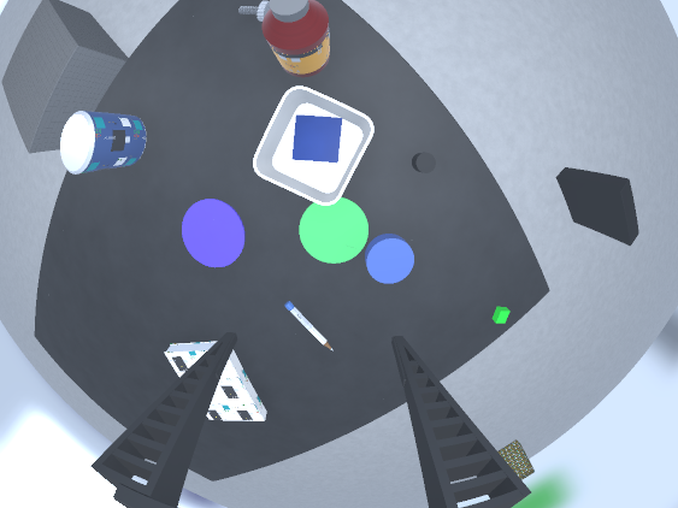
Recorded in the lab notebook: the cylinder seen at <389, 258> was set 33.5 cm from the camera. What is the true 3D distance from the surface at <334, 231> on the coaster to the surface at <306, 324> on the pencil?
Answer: 14.1 cm.
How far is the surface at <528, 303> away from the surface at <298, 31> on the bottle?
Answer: 50.9 cm.
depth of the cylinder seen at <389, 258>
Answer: 33.5 cm.
